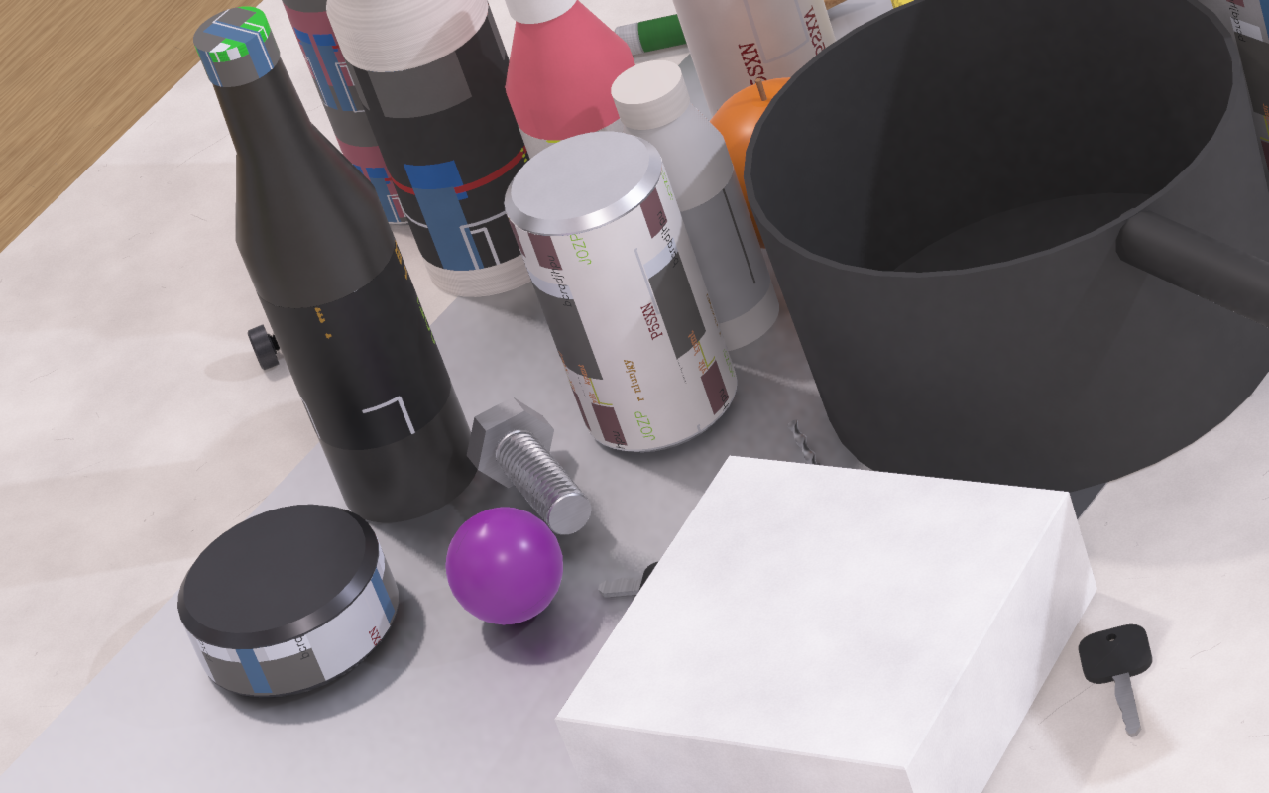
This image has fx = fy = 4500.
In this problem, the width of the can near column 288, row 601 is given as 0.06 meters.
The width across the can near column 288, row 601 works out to 0.06 meters.
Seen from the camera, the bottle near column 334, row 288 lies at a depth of 1.29 meters.
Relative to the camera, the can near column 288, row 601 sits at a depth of 1.28 meters.
